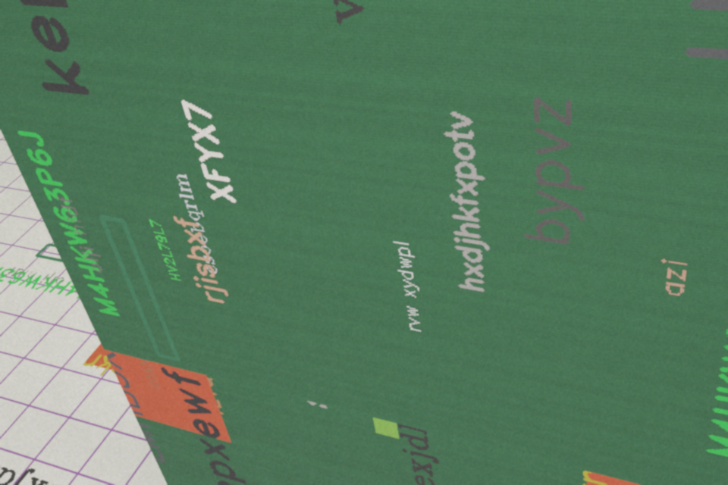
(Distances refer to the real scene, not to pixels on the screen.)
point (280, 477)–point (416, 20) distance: 18 centimeters
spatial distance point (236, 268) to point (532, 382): 8.1 centimeters
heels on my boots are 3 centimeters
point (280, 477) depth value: 28.7 centimeters
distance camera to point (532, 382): 20.7 centimeters
